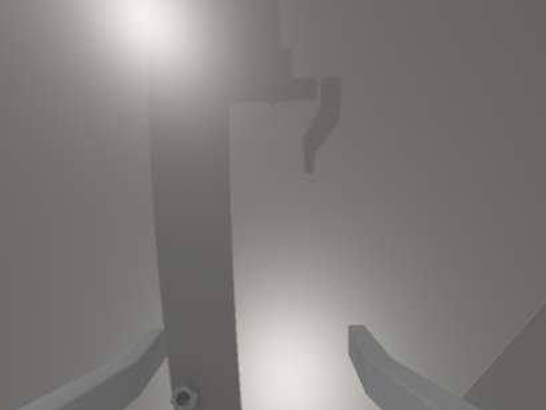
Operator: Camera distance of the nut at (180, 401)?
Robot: Approximately 26.5 cm.
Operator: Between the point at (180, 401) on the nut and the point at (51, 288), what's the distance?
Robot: I get 14.6 cm.
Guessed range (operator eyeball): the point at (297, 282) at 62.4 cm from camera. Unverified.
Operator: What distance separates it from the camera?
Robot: Looks like 27.1 cm.
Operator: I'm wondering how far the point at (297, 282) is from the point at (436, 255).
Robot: Estimated: 11.9 cm.
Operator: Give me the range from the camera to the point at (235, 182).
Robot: I'd estimate 27.3 cm.
